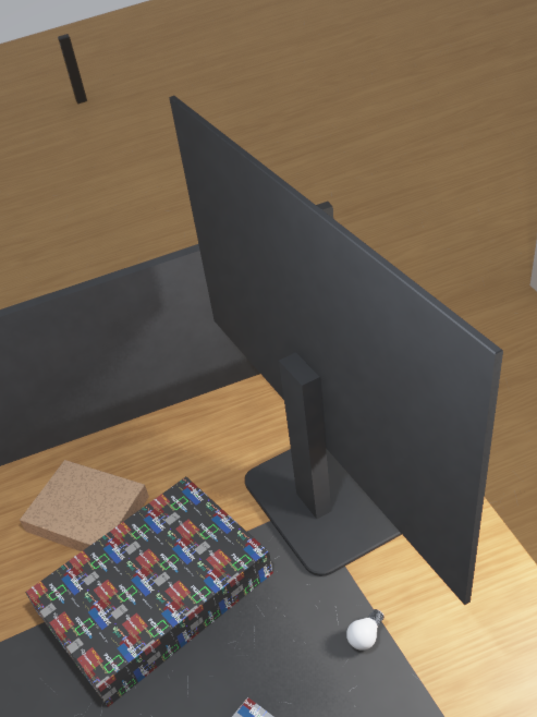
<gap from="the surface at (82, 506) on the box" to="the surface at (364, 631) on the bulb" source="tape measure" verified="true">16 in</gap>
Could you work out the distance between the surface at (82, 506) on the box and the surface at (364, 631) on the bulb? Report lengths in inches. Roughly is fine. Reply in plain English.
Taking depth into account, the surface at (82, 506) on the box and the surface at (364, 631) on the bulb are 16 in apart.
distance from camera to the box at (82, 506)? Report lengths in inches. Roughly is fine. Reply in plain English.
The box at (82, 506) has a depth from the camera of 42 in.
